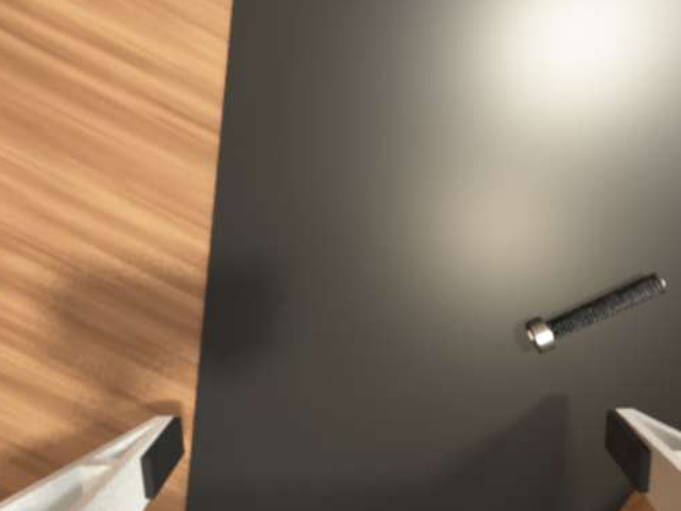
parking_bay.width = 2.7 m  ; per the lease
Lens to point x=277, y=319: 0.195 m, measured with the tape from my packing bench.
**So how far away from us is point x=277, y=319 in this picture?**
0.195 m

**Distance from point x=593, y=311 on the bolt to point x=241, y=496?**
approximately 0.152 m

